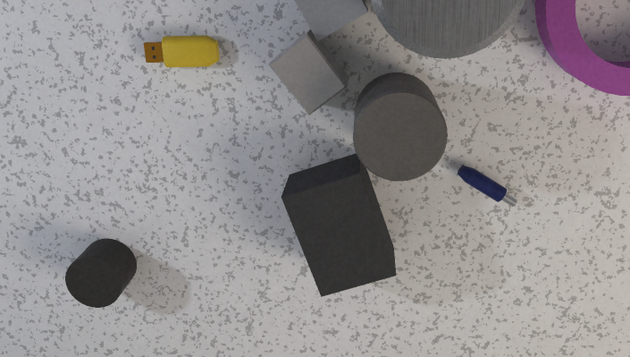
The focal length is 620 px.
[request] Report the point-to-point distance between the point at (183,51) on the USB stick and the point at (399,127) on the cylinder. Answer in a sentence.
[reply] The direct distance between the point at (183,51) on the USB stick and the point at (399,127) on the cylinder works out to 14.2 cm.
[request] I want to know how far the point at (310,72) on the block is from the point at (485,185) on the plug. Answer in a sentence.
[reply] A straight line from the point at (310,72) on the block to the point at (485,185) on the plug would be 13.5 cm long.
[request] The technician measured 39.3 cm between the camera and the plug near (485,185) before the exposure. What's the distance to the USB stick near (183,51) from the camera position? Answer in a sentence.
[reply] The distance from the camera to the USB stick near (183,51) is 38.1 cm.
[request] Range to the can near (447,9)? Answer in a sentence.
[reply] The distance from the camera to the can near (447,9) is 25.3 cm.
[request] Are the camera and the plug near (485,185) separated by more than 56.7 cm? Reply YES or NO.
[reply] NO
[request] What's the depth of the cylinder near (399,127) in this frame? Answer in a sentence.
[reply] The cylinder near (399,127) has a depth from the camera of 33.7 cm.
